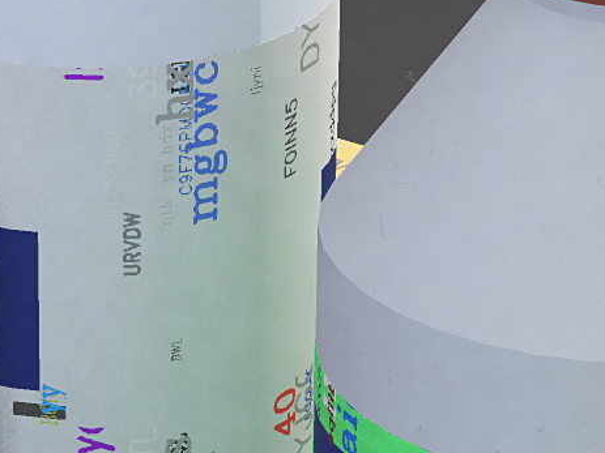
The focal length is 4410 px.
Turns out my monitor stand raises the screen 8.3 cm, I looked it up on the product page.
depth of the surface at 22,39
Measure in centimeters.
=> ~53.4 cm
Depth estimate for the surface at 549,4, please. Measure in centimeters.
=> ~46.9 cm
